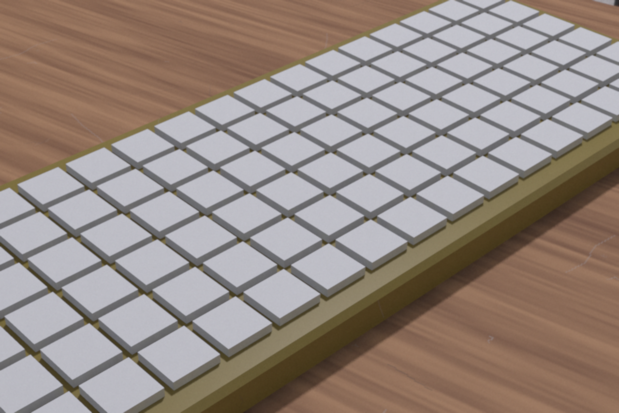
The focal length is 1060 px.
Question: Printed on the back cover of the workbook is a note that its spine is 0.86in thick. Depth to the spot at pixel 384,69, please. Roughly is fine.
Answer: approx. 17in

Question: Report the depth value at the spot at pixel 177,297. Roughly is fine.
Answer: approx. 12in

